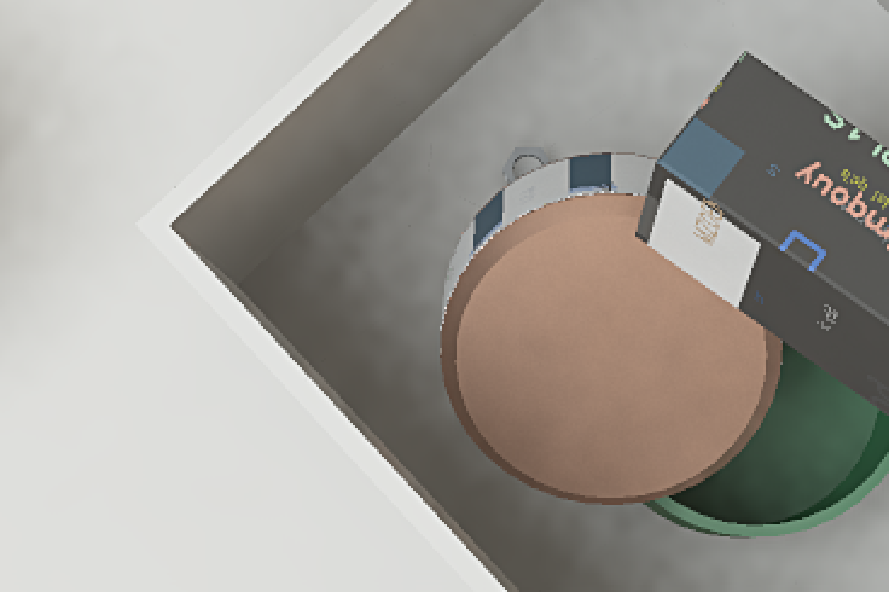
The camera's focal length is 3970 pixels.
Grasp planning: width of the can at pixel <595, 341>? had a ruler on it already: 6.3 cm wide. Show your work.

Physical size ~ 6.3 cm (as stated)
So the width is 6.3 cm.
